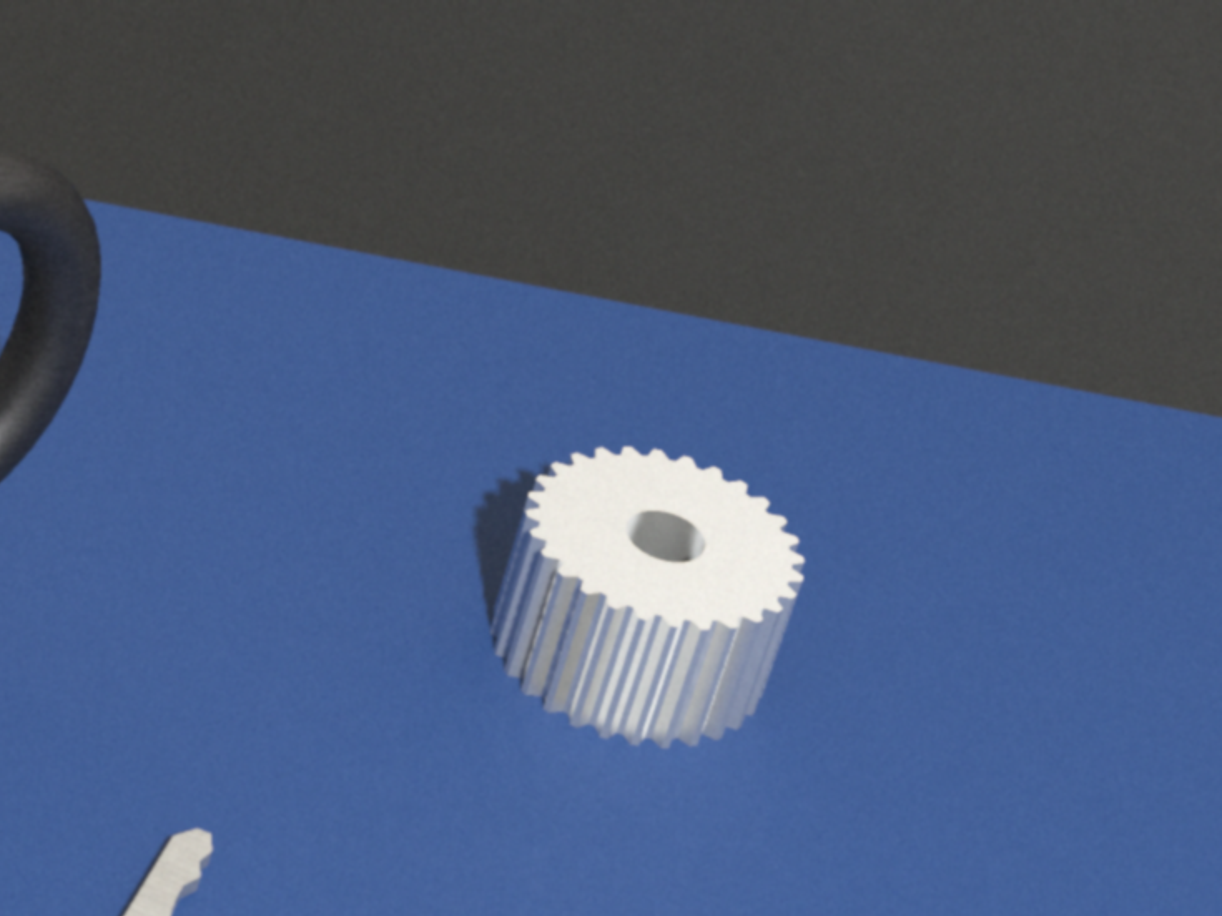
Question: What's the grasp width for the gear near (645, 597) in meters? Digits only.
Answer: 0.037

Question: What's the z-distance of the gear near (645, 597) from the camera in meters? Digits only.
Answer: 0.661

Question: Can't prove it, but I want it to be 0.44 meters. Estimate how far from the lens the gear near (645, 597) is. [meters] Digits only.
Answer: 0.661

